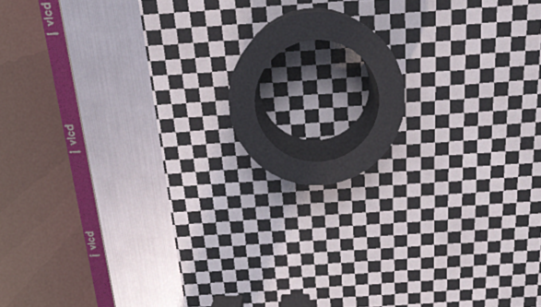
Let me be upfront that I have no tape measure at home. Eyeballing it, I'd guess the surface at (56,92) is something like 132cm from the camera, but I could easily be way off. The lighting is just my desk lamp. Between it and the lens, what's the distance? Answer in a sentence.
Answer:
In camera coordinates, the surface at (56,92) has a depth of 112cm.
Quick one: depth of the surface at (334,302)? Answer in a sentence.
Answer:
The distance between the lens and the surface at (334,302) is 42.3cm.
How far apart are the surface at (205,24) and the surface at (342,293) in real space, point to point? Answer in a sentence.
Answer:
As the crow flies, the surface at (205,24) to the surface at (342,293) is 22.8cm.
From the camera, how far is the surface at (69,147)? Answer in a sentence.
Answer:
The range from the camera to the surface at (69,147) is 115.6cm.
